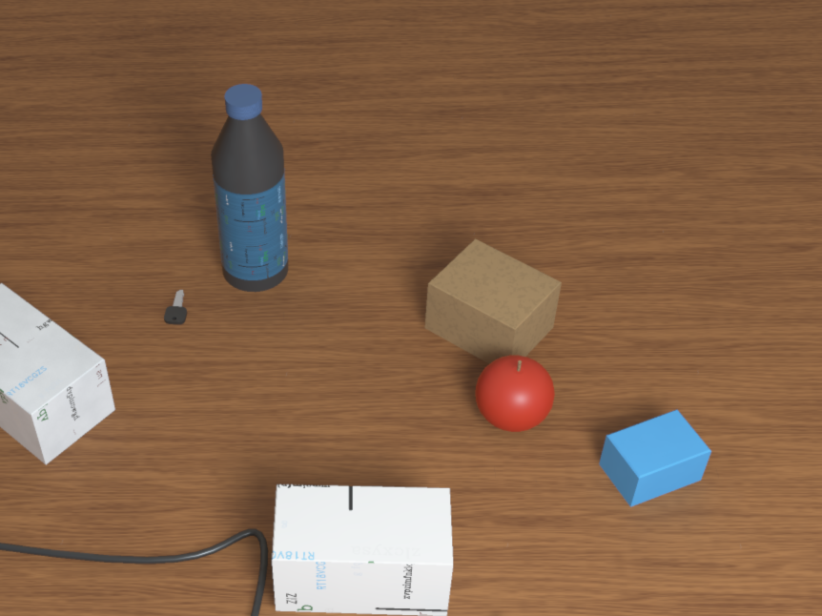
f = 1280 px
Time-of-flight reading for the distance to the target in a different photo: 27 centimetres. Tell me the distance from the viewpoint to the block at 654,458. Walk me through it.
Actual span ≈ 7.4 cm
Endpoints: (607, 475), (701, 439)
Apparent span = √((701 - 607)² + (475 - 439)²) = 101 px
Depth = focal length · actual span / apparent span = 1280 · 7.4 / 101 = 93.8 cm
